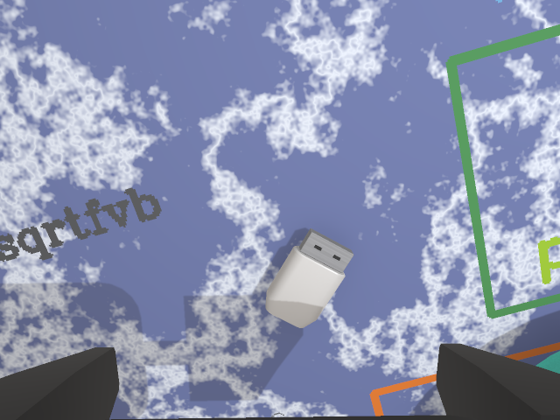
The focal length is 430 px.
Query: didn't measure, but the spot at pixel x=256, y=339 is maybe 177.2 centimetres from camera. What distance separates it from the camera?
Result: The camera is 18.8 centimetres from the spot at pixel x=256, y=339.
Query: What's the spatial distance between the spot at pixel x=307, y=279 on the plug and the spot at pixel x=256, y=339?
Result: That's roughly 4.1 centimetres.
